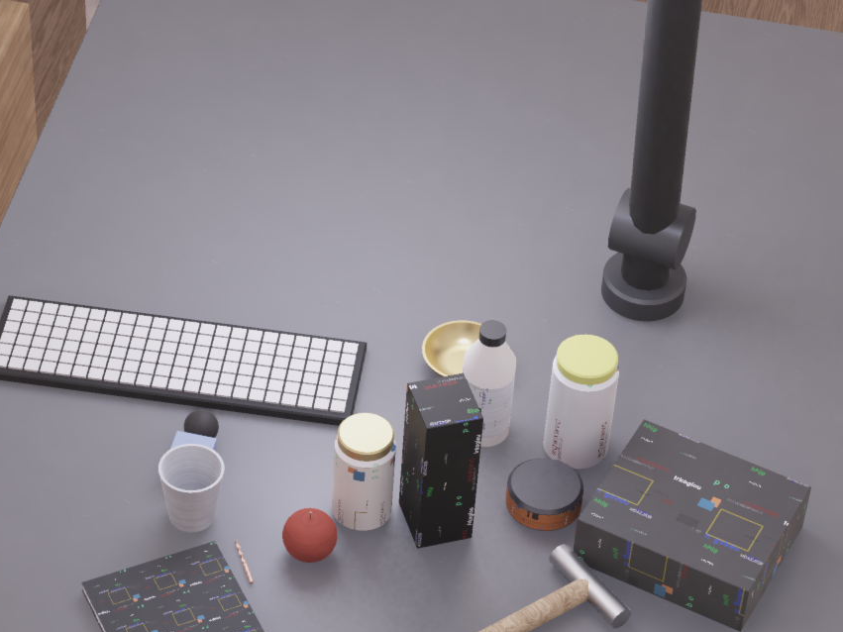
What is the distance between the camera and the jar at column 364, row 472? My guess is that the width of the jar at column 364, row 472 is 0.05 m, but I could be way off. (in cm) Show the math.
Real span ≈ 6.5 cm
Opposite edges: (334, 469), (393, 473)
Span in the image = sqrt((393 - 334)^2 + (473 - 469)^2) = 59 px
Focal length ≈ 2870 px
Distance from the camera = focal length * real span / span in the image = 2870 * 6.5 / 59 = 316.2 cm
